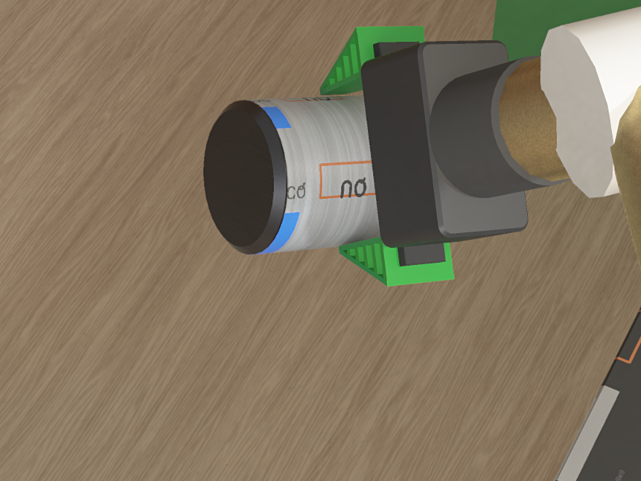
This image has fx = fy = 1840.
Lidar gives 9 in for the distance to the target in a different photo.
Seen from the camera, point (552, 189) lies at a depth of 98 in.
